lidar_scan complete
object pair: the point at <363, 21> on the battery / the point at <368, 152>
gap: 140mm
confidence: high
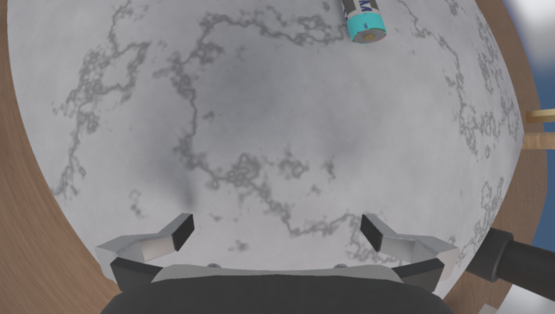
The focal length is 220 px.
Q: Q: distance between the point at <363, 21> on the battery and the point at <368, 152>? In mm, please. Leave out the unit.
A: 140
